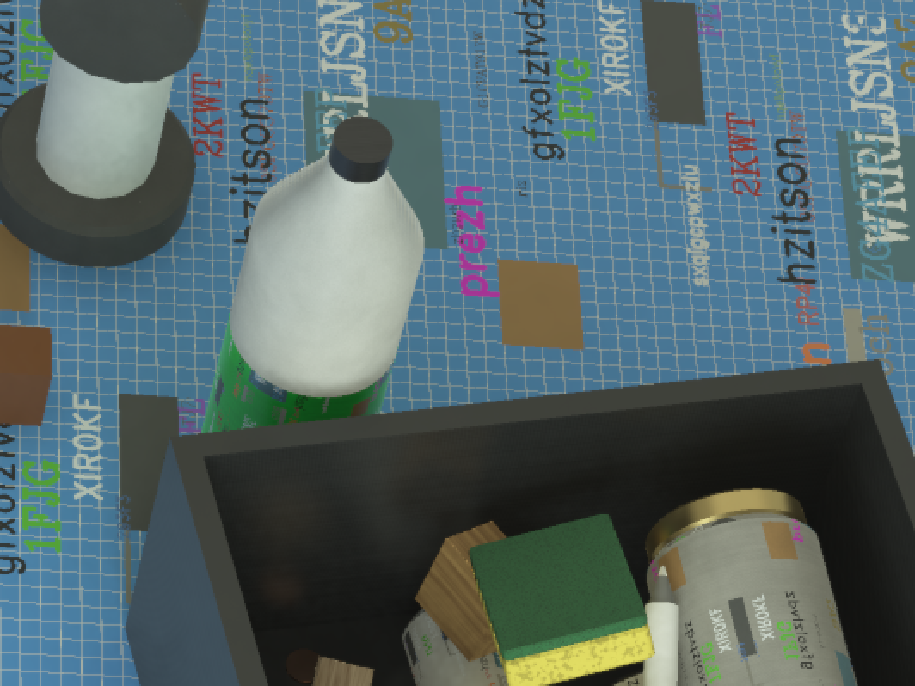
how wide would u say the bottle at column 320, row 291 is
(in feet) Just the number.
0.3
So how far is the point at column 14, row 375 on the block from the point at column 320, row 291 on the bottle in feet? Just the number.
0.8
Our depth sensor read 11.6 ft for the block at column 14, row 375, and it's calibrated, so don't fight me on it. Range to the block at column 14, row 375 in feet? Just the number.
11.6
